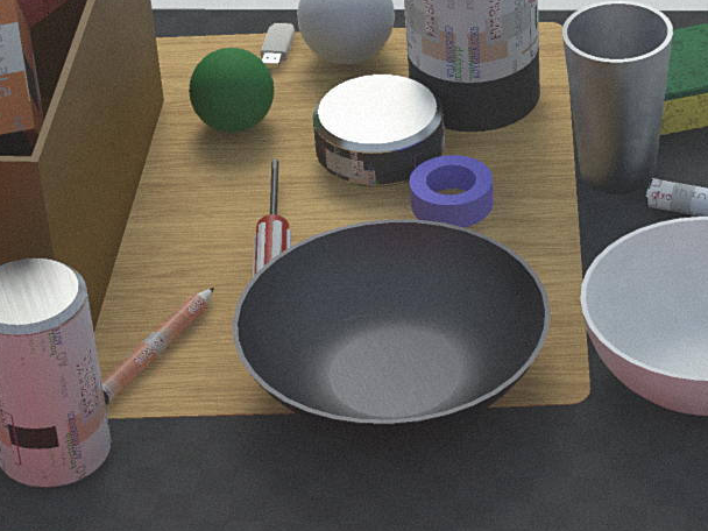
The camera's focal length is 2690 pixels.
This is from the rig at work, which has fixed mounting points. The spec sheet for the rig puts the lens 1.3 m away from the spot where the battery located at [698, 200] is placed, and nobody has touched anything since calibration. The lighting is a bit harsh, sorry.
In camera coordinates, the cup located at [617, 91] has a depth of 1.3 m.
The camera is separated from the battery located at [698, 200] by 1.3 m.
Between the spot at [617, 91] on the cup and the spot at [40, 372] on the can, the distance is 0.3 m.
